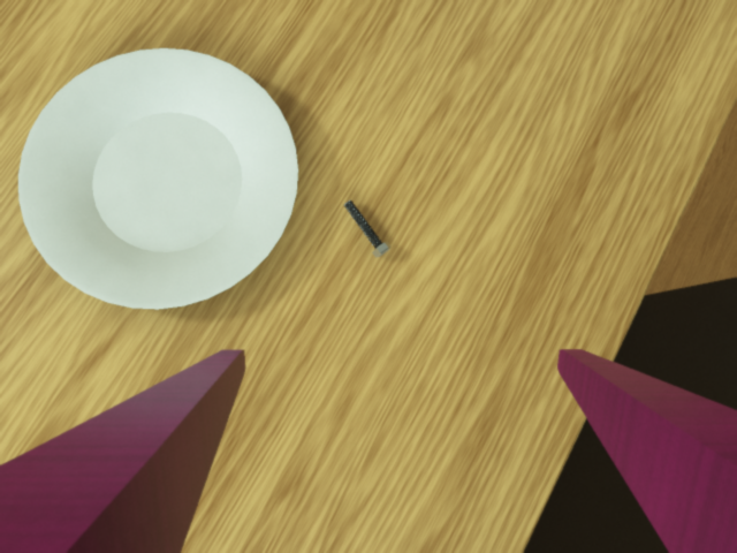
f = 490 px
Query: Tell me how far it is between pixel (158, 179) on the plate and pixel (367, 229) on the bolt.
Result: 0.119 m
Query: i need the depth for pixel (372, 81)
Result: 0.293 m
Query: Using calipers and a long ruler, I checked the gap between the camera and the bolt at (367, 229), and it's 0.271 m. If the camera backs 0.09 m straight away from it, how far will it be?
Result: 0.361 m
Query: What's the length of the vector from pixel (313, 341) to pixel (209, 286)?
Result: 0.062 m
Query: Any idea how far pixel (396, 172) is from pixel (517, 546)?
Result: 0.213 m
